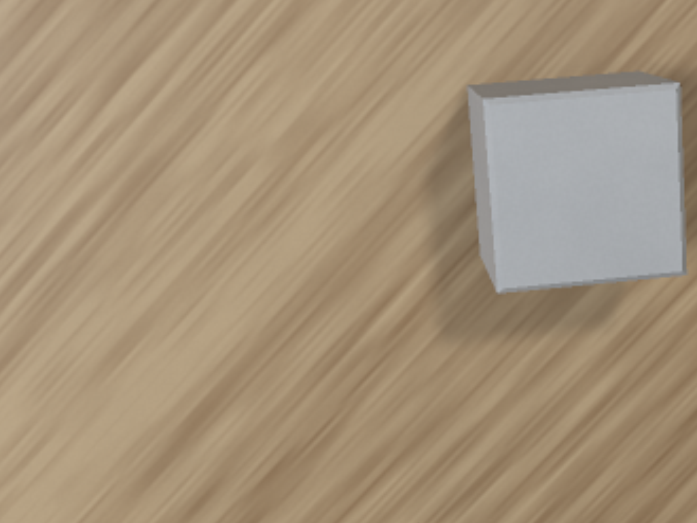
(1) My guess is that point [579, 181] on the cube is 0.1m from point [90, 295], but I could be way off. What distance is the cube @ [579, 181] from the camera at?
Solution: 0.215m.
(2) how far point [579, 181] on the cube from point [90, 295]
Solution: The distance is about 0.107m.
